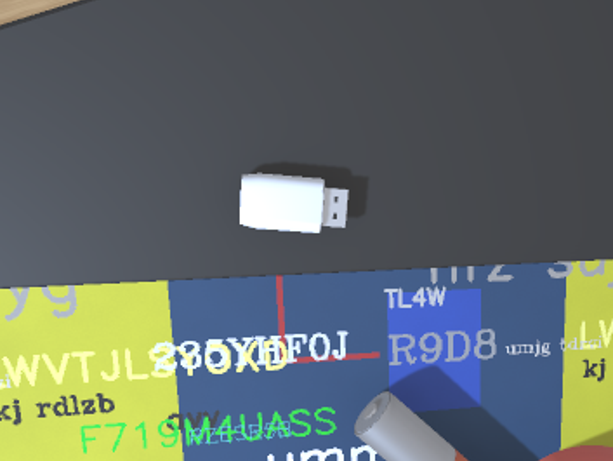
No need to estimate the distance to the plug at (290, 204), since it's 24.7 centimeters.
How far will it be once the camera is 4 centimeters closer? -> 20.7 centimeters
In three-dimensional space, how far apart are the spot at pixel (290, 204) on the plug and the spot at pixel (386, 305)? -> about 5.5 centimeters
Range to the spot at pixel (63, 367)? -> about 26.5 centimeters
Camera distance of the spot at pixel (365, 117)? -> about 25.2 centimeters
